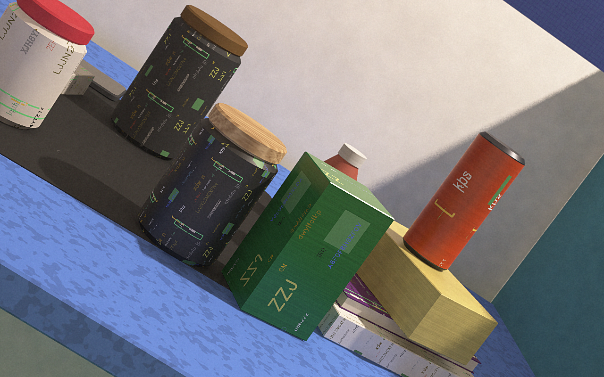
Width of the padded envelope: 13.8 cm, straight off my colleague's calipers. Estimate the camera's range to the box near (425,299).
Around 100.2 cm.

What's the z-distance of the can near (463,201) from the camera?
Looks like 104.9 cm.

